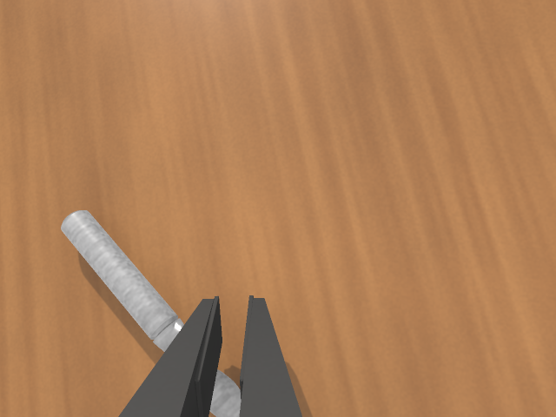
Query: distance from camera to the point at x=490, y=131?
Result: 97 mm
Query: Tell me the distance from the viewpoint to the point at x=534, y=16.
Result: 101 mm
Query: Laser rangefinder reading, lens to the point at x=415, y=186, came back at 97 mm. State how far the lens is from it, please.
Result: 97 mm
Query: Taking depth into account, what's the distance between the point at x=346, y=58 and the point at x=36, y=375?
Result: 101 mm
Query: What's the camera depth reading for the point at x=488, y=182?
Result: 95 mm
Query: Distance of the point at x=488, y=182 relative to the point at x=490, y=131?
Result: 11 mm
